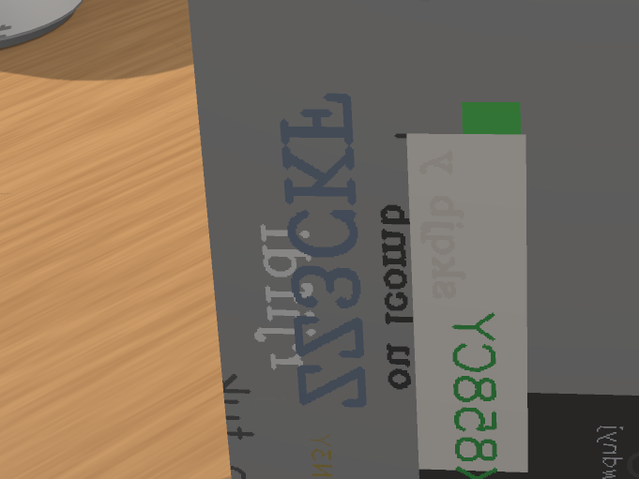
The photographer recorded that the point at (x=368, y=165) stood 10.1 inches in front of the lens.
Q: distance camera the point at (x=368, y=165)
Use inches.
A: 10.1 inches
